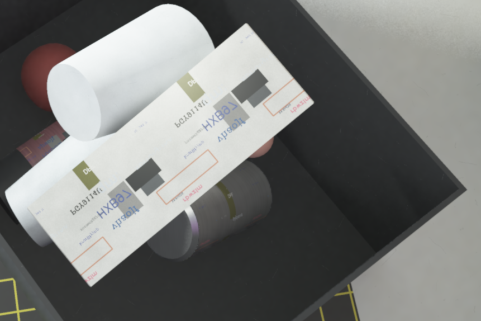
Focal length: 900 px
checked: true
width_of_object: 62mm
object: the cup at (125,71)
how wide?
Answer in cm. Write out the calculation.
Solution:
Actual size ~ 6.2 cm (your figure)
No estimate is needed, so the answer is 6.2 cm.
